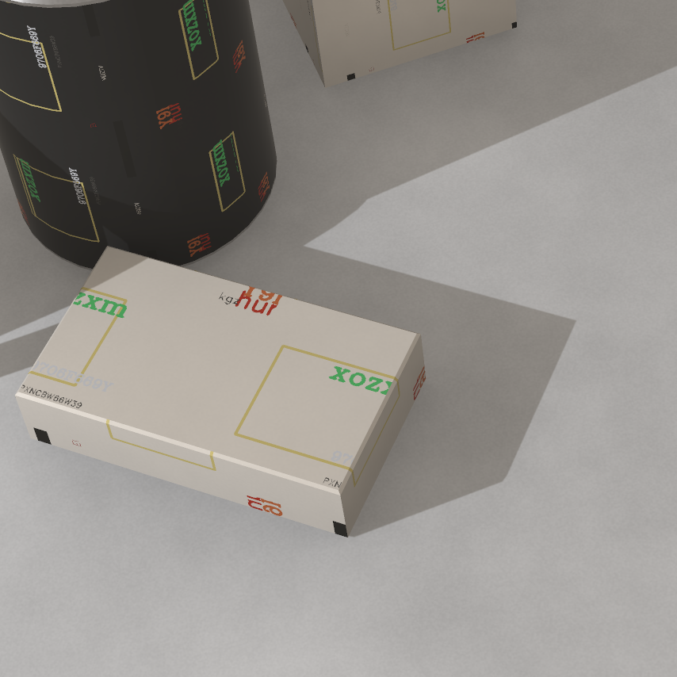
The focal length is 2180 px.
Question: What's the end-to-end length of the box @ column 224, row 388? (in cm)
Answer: ~9.3 cm

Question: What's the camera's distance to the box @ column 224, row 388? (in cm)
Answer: ~54.9 cm

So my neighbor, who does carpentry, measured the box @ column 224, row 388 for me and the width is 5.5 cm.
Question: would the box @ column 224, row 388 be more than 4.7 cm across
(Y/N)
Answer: Y

